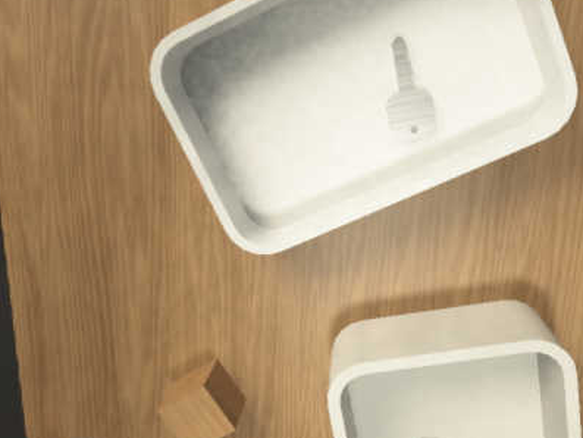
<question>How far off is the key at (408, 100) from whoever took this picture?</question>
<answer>Depth: 0.302 m.</answer>
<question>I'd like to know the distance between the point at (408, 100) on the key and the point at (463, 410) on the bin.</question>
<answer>My estimate is 0.191 m.</answer>
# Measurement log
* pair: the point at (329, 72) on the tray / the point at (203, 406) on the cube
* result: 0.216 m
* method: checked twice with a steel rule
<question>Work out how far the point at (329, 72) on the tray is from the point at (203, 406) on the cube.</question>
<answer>I get 0.216 m.</answer>
